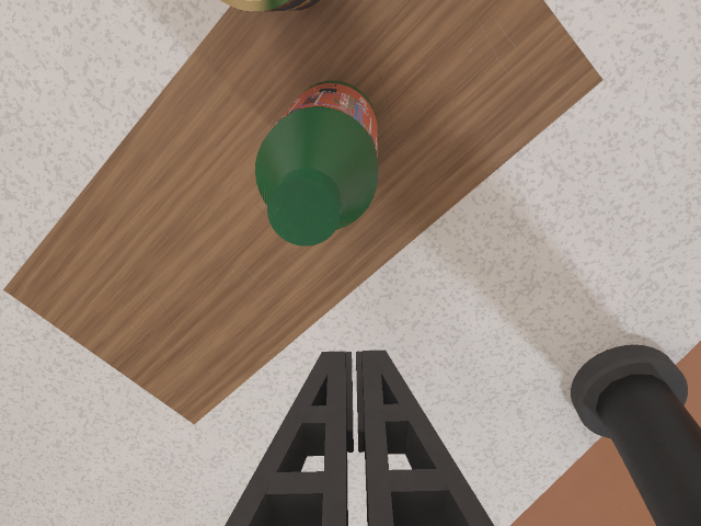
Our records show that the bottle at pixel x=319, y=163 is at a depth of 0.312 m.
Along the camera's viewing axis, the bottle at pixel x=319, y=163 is 0.312 m out.
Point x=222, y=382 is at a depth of 0.656 m.
